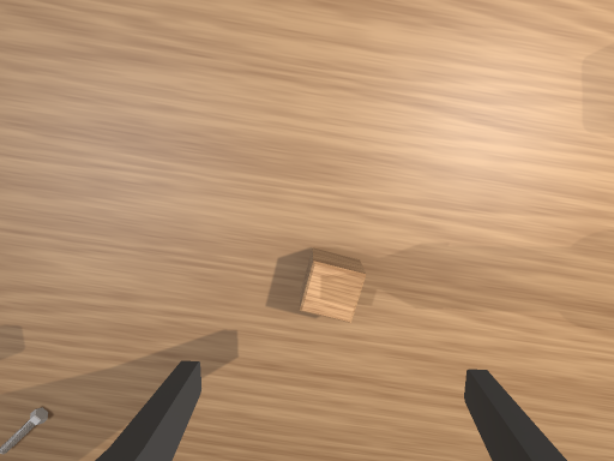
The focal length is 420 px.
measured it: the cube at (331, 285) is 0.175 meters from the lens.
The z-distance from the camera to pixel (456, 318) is 0.204 meters.
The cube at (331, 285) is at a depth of 0.175 meters.
